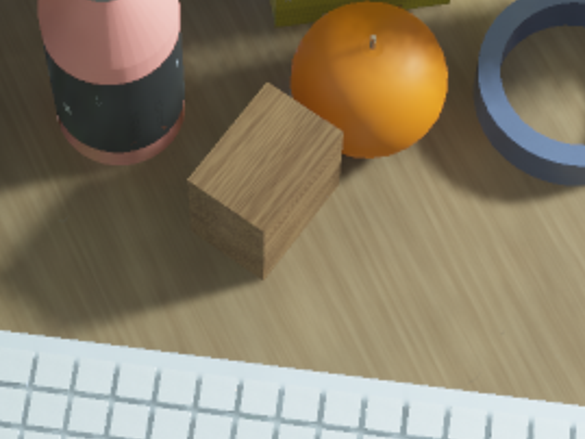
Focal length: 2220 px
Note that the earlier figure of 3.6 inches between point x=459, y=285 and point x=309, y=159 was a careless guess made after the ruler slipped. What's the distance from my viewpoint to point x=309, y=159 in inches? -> I'd estimate 39.7 inches.
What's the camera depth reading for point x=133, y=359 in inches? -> About 40.2 inches.
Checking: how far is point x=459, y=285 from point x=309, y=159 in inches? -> 4 inches
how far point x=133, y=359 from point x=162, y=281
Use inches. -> That's roughly 1.9 inches.
